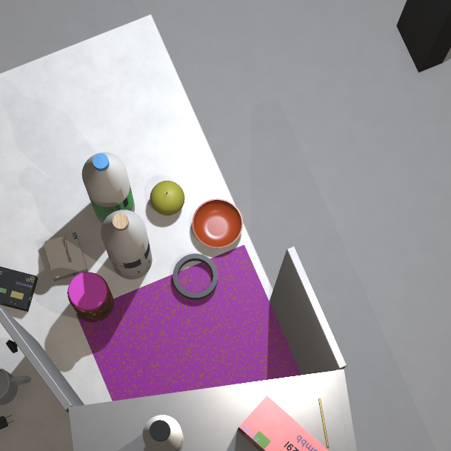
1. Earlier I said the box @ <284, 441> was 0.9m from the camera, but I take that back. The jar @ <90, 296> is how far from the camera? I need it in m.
2.1m.
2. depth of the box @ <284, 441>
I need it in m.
1.6m.
